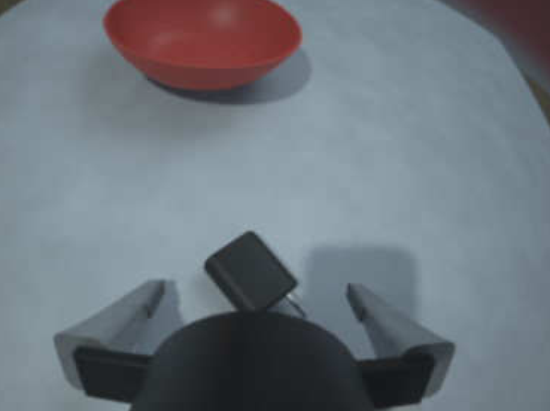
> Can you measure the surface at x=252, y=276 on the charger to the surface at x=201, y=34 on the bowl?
24.5 cm
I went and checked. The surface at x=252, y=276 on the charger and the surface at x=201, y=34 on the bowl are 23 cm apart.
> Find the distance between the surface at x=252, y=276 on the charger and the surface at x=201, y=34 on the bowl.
23 cm
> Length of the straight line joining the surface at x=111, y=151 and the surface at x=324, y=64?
21.2 cm
